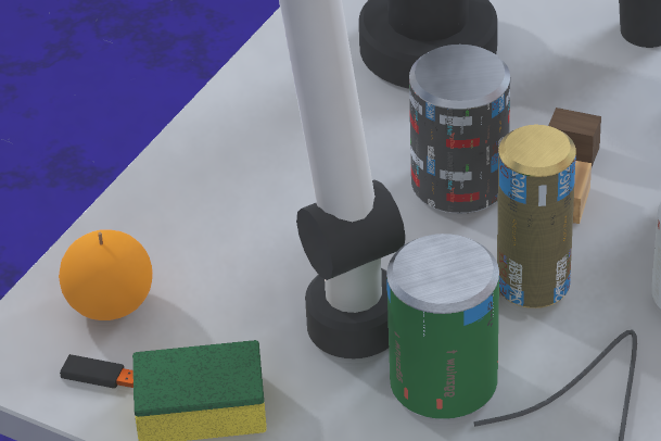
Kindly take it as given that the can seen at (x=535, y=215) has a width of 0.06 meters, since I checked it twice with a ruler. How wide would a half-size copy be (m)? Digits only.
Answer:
0.03
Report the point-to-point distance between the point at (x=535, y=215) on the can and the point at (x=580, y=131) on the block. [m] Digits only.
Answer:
0.21
